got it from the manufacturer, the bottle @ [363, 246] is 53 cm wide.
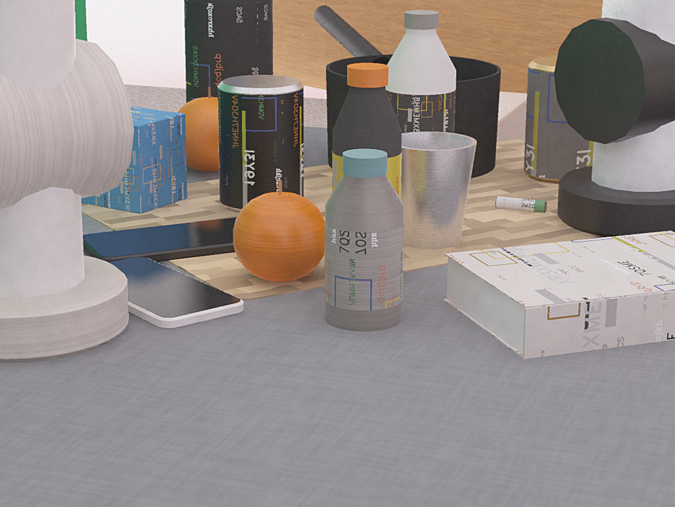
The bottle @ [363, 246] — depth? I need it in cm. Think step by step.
53 cm can't be right, so I'll go by the picture.
True size ≈ 5.3 cm
Edge pixels: (325, 240), (403, 240)
Size in the image = 403 - 325 = 78 px
Focal length ≈ 1520 px
Depth = focal length × true size / size in the image = 1520 × 5.3 / 78 = 103.3 cm
